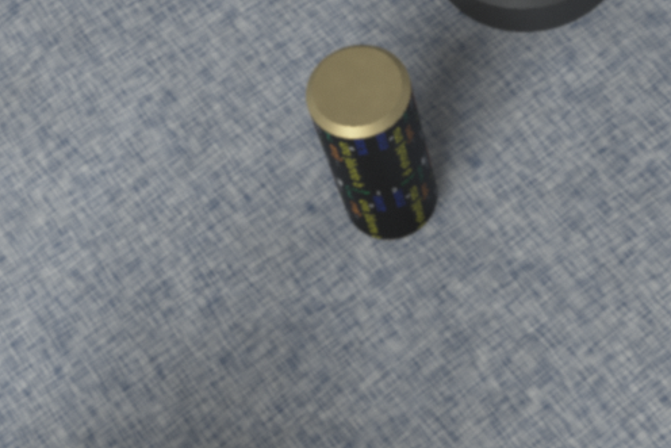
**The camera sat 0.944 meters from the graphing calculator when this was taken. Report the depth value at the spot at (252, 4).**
~1.043 meters

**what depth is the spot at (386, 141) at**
~0.856 meters

